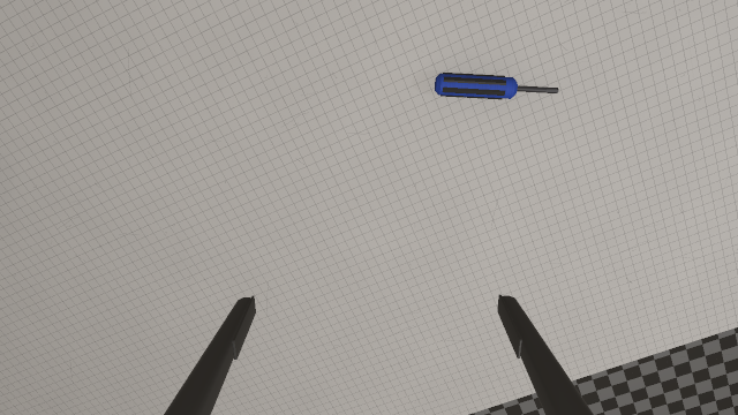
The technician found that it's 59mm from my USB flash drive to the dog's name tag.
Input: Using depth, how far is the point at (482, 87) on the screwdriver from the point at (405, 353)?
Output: Around 276mm, point to point.
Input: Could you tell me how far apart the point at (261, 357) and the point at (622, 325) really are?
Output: Close to 366mm.
